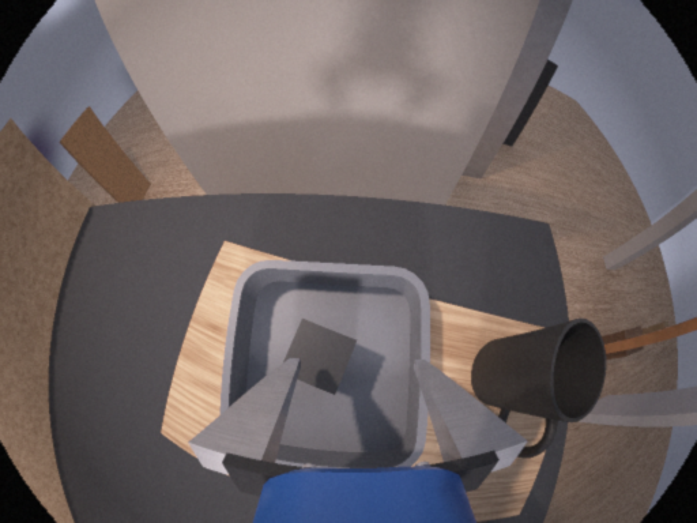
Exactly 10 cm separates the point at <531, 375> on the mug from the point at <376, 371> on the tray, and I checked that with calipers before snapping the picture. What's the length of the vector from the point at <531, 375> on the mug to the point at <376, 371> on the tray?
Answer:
10 cm.
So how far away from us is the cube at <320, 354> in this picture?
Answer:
12.8 cm.
